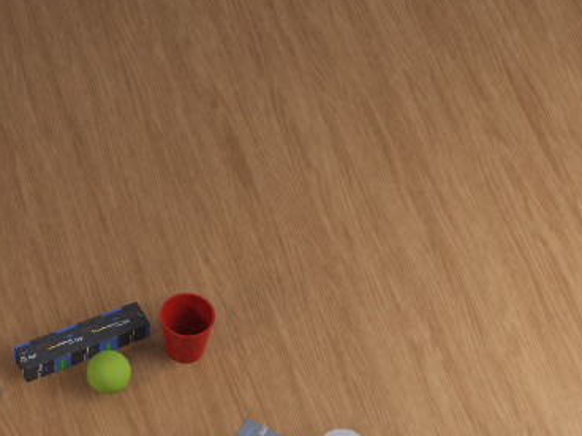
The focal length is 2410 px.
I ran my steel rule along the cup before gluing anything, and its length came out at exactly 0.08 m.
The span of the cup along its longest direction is 0.08 m.
